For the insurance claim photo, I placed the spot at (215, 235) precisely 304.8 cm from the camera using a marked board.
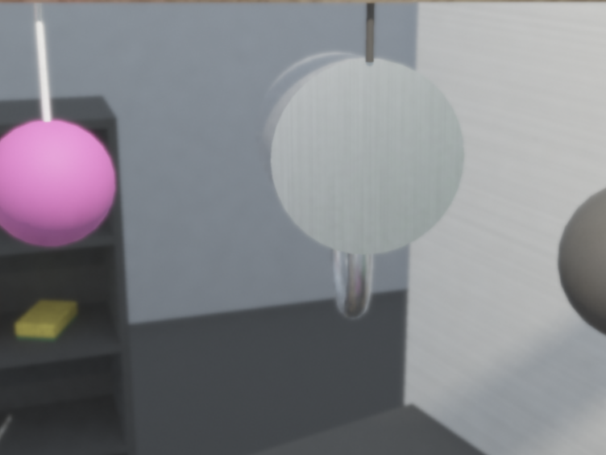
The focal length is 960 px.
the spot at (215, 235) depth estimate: 304.8 cm.
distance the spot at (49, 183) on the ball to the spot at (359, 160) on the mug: 10.3 cm.
